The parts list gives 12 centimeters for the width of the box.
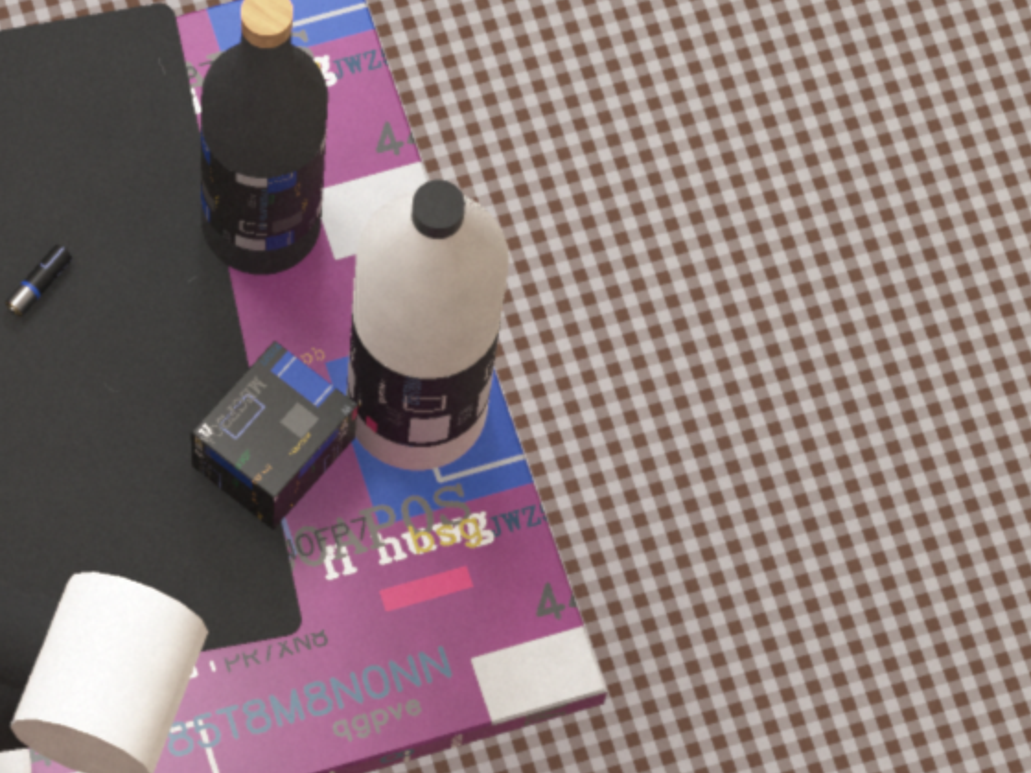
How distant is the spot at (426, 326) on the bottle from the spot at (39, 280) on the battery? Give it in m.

0.45 meters

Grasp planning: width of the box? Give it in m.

0.12 meters

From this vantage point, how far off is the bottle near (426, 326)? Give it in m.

3.67 meters

